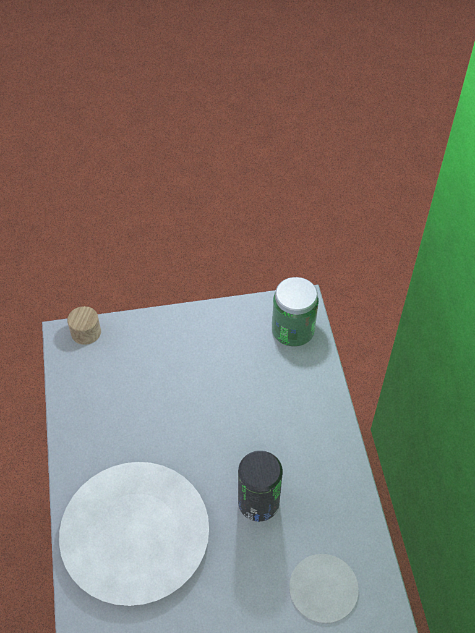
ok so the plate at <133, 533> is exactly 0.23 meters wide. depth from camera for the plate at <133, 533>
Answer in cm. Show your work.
Physical span = 23.0 cm (given)
Edges: (80, 587), (187, 480)
Span in pixels = sqrt((187 - 80)^2 + (587 - 480)^2) = 151 px
Focal length: about 850 px
Distance from the camera = focal length * physical span / span in pixels = 850 * 23.0 / 151 = 129.5 cm
